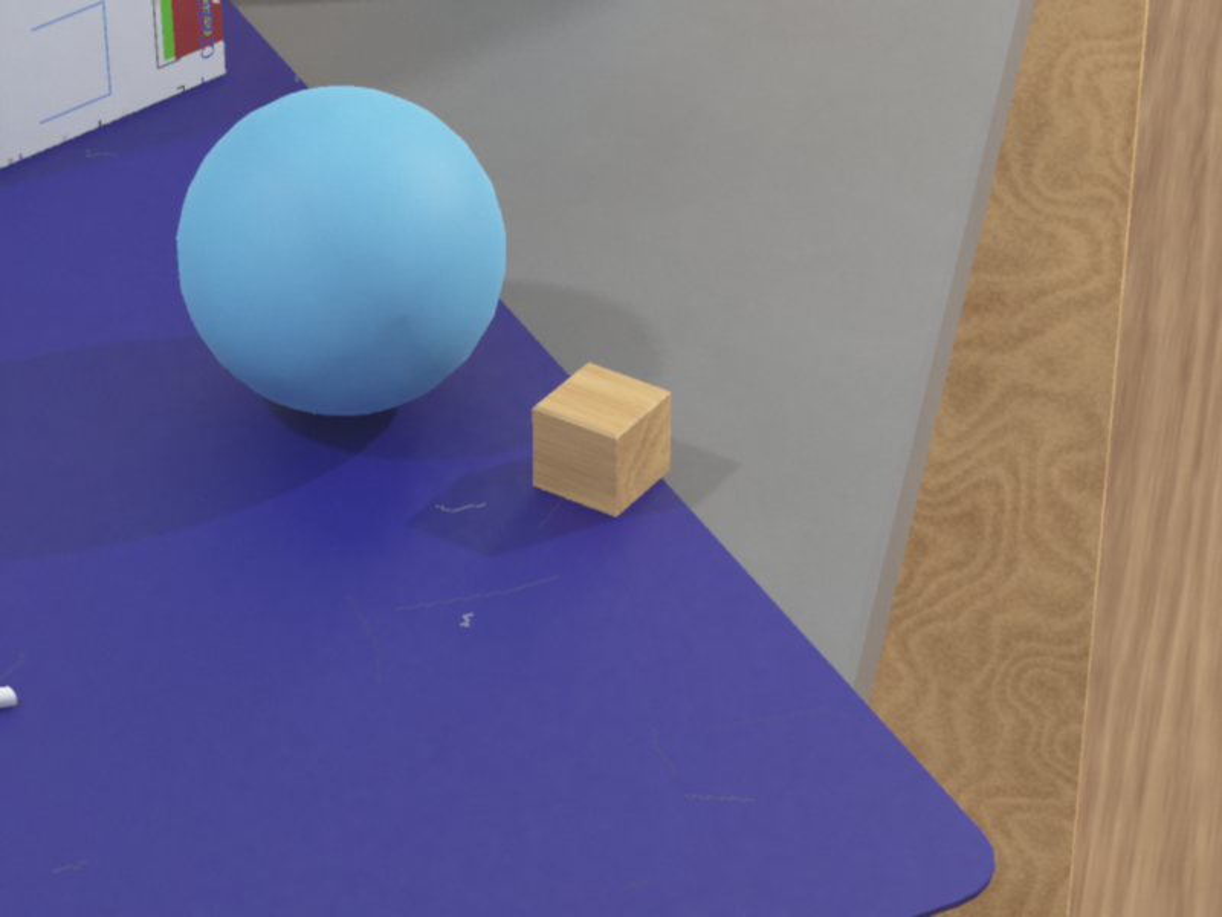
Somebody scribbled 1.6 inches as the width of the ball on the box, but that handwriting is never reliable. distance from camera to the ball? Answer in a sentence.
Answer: It's roughly 30.9 inches from the lens.
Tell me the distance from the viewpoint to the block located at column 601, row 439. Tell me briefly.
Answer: About 31.1 inches.
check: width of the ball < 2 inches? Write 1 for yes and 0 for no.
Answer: 0
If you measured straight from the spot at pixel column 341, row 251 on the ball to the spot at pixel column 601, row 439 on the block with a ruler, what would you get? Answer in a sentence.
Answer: They're about 2.5 inches apart.
